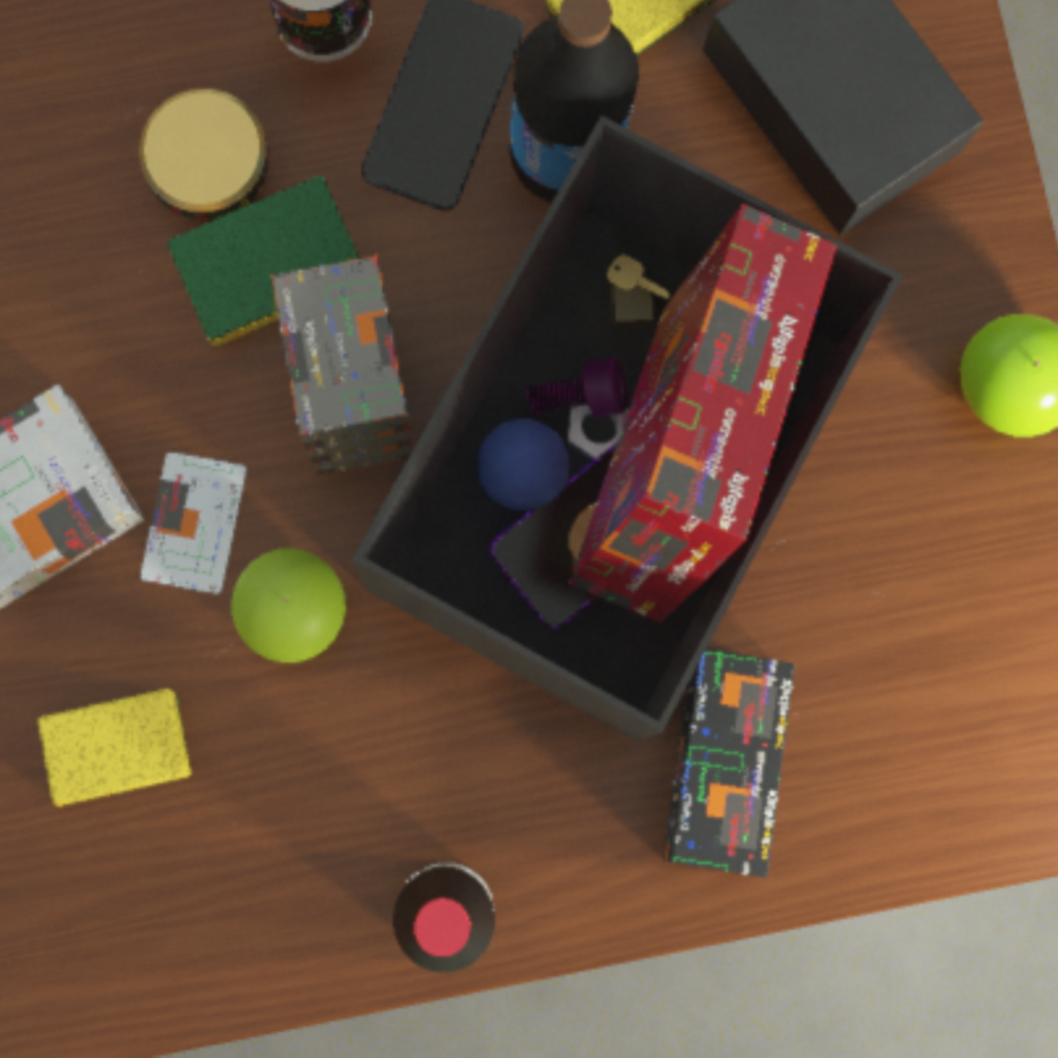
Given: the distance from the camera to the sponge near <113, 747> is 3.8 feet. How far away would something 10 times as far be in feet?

38

